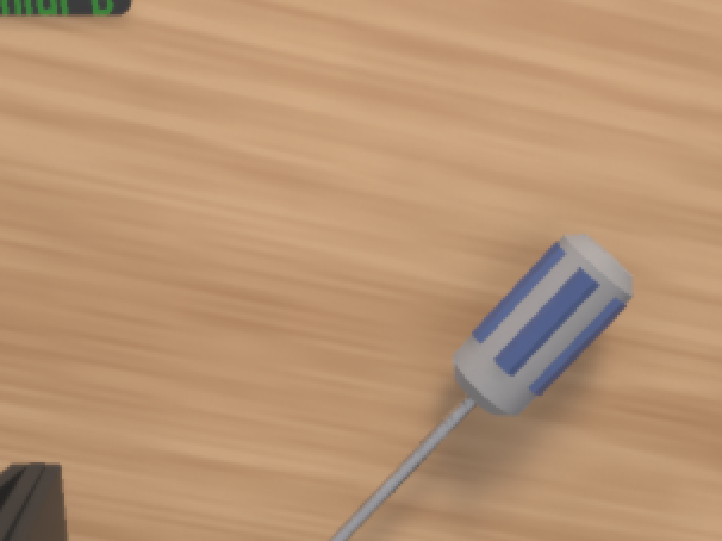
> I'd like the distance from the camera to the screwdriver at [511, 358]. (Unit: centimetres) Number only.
21.9
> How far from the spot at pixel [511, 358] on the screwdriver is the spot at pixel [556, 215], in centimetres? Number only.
3.4
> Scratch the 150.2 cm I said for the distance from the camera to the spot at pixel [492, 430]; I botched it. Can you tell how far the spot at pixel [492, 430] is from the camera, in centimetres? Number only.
24.6
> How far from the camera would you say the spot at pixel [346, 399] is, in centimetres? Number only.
24.2
